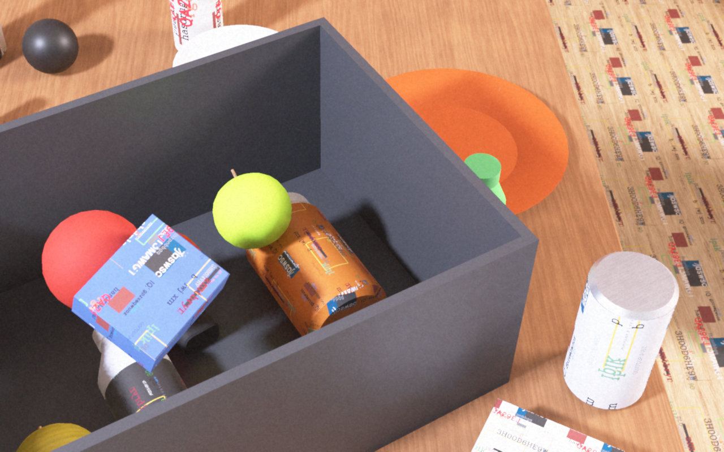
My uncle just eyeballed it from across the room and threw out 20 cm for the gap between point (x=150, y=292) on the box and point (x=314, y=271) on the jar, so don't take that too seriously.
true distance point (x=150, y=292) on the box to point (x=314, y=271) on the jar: 15.8 cm
